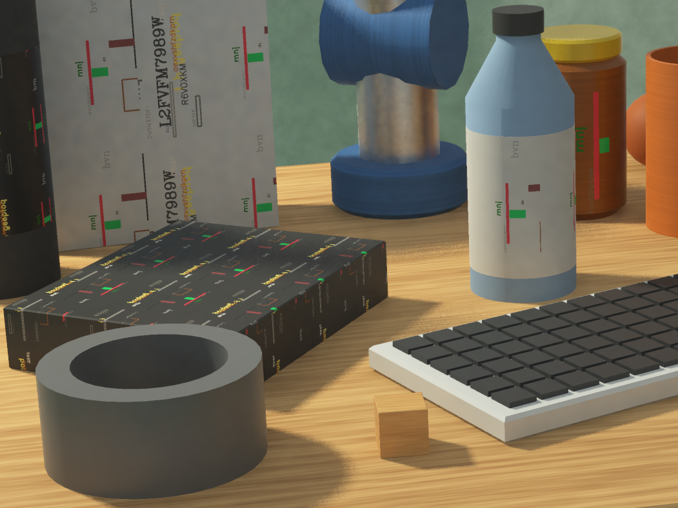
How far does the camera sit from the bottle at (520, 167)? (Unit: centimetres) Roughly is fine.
Around 111 cm.
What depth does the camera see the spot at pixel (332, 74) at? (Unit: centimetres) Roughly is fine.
Around 133 cm.
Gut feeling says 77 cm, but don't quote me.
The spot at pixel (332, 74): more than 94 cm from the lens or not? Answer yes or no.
Yes.
